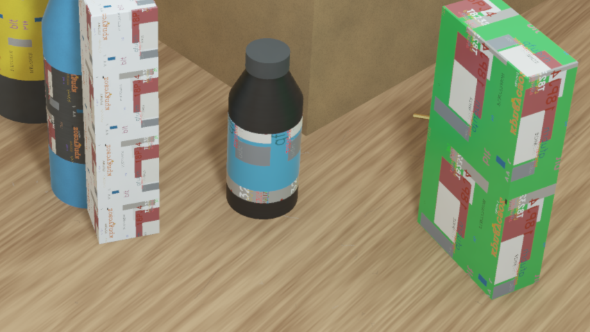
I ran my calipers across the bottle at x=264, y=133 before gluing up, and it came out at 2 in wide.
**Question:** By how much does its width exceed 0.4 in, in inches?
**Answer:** 1.6 in

